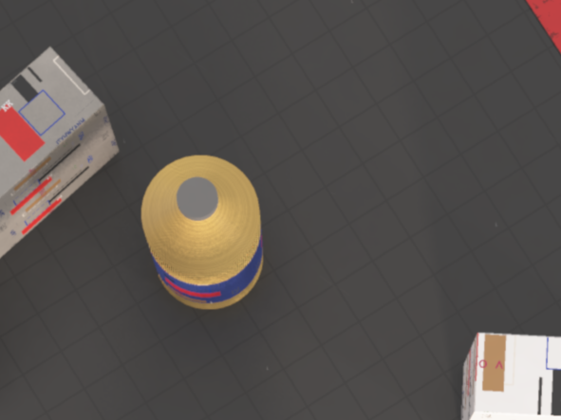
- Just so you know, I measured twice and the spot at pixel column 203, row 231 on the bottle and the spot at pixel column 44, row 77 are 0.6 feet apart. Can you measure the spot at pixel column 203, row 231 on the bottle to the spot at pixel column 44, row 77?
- 0.6 feet.
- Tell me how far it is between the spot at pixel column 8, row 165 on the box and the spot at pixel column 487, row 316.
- 1.4 feet.
